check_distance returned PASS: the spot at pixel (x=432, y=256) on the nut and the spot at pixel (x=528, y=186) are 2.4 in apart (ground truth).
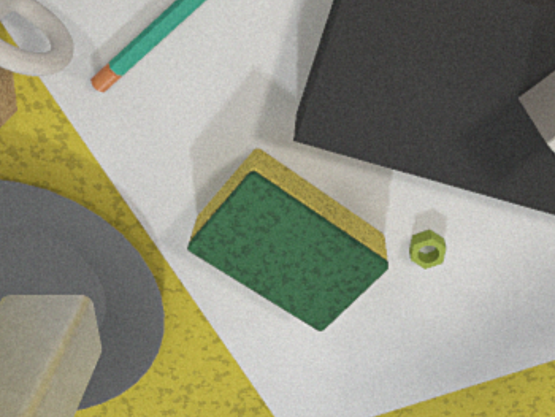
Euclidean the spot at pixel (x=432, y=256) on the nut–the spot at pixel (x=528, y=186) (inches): 2.4
